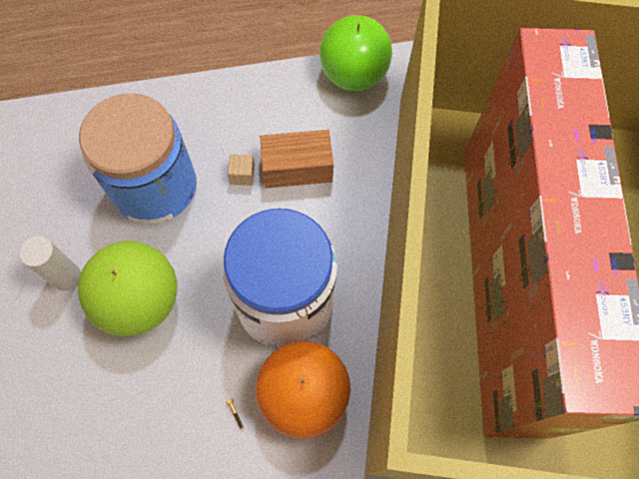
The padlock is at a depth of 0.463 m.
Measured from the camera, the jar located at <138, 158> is 0.505 m away.
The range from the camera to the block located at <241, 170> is 0.595 m.
